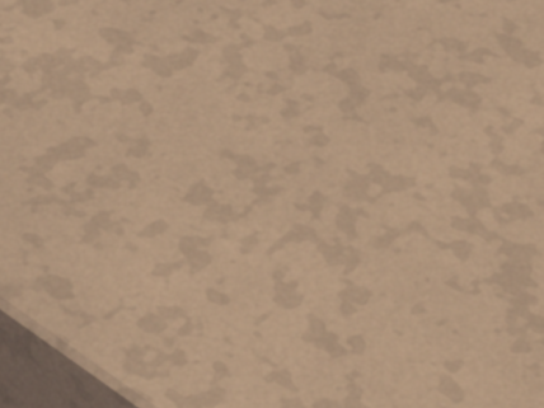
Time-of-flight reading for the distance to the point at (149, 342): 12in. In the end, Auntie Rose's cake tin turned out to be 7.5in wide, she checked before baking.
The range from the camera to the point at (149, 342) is 12in.
